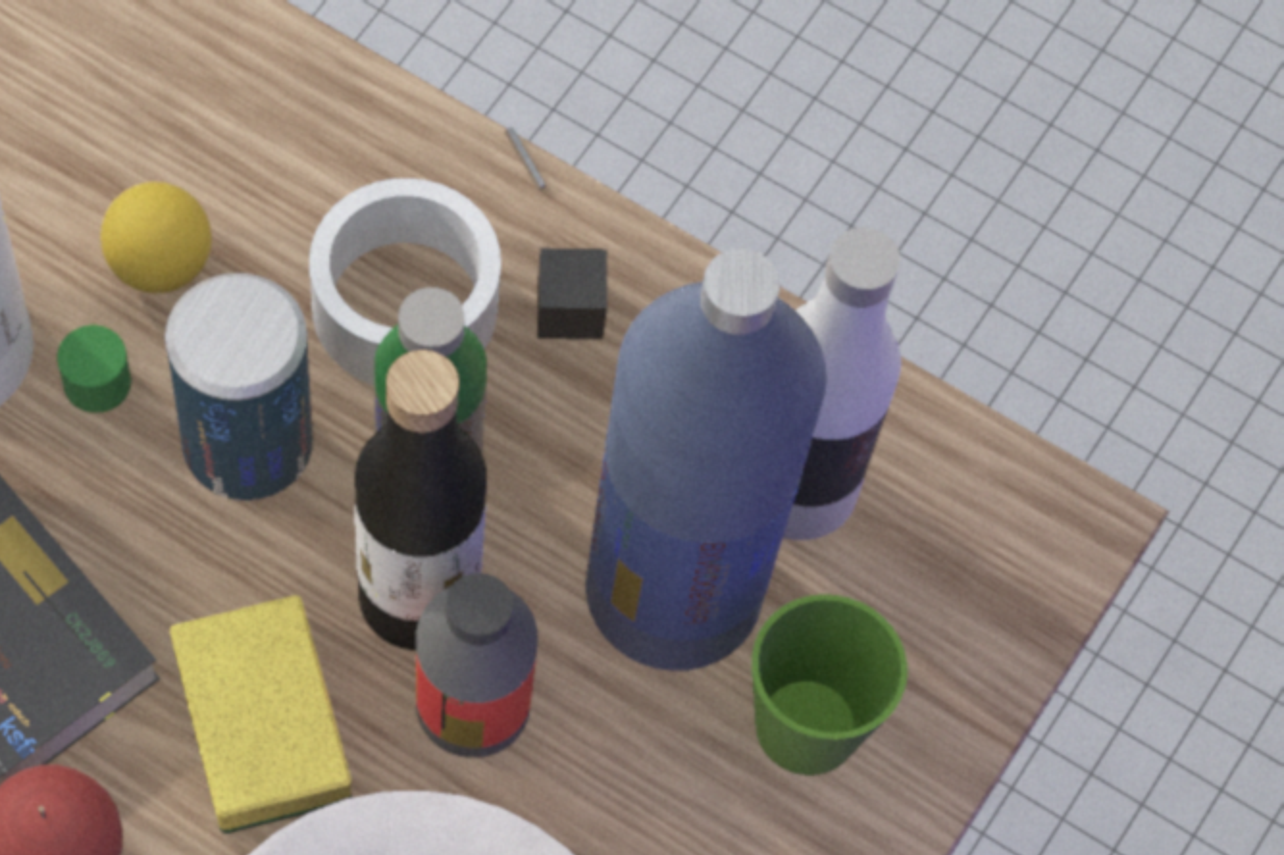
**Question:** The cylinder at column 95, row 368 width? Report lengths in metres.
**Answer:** 0.03

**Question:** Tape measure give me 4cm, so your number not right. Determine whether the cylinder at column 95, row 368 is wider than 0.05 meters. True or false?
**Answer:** False

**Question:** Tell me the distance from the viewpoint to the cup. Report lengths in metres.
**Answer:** 1.66

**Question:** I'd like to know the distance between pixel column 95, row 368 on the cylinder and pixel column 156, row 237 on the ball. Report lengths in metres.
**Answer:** 0.08

